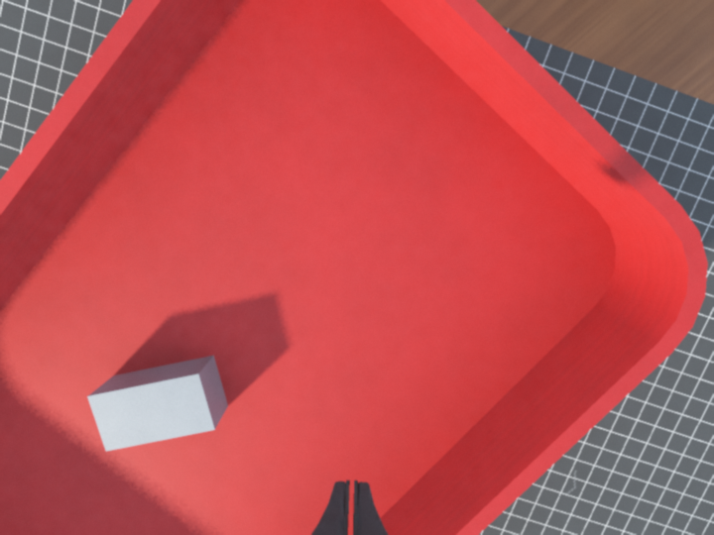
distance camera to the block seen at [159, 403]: 17.3 cm
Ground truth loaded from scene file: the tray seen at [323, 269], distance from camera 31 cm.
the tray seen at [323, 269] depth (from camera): 31 cm
